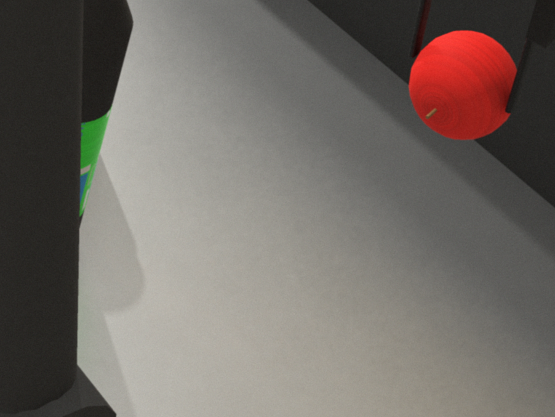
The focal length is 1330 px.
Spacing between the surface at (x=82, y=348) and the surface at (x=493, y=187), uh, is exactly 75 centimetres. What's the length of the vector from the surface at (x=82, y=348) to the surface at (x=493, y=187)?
75 centimetres.

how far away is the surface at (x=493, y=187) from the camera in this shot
198 centimetres.

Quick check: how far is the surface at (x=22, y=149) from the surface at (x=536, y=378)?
101 centimetres.

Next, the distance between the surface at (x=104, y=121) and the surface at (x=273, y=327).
33 centimetres.

